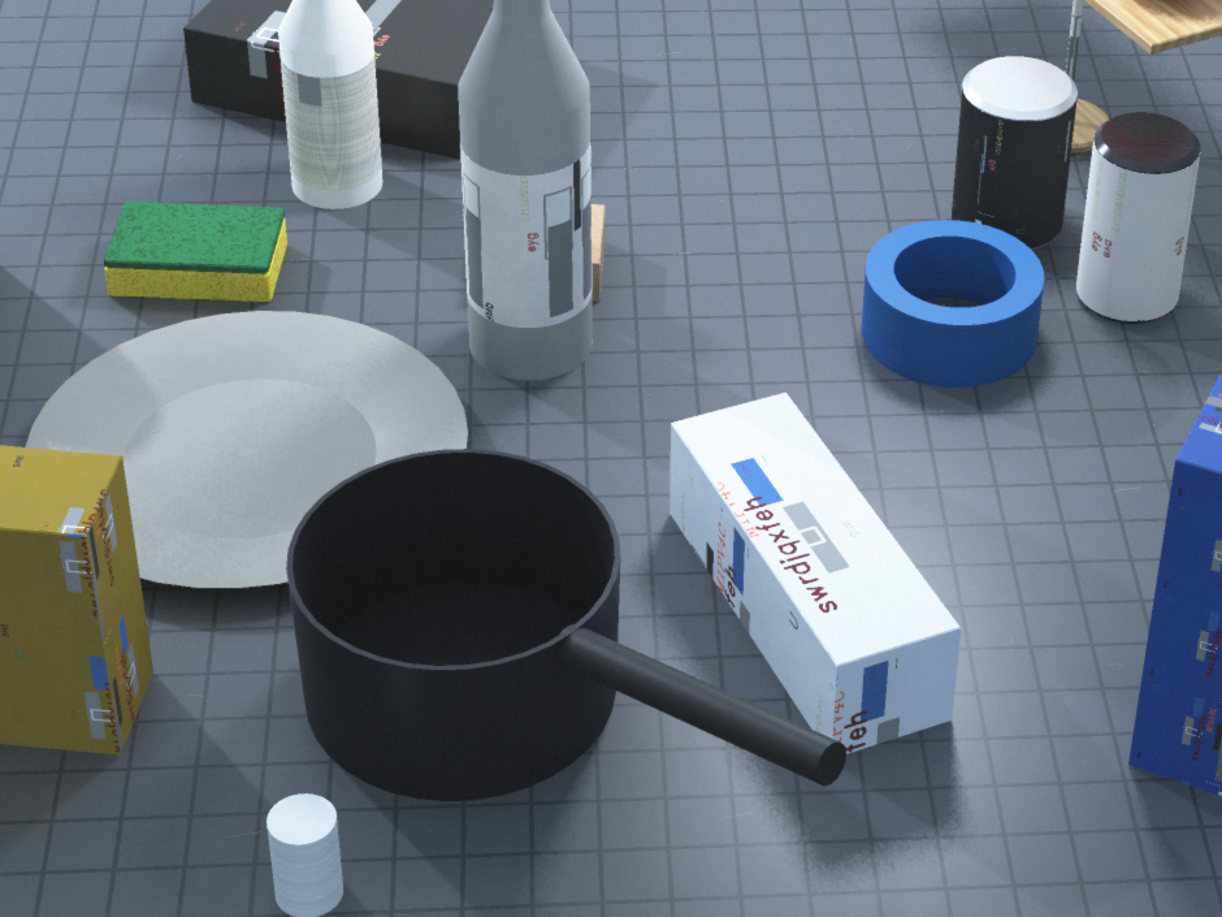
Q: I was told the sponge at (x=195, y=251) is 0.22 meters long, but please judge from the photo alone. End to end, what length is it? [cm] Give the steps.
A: Depth ≈ 174.2 cm
Edges: (108, 248), (282, 255)
Size in the image = sqrt((282 - 108)^2 + (255 - 248)^2) = 174 px
Focal length ≈ 2790 px
Physical size = depth * size in the image / focal length = 174.2 * 174 / 2790 = 10.9 cm
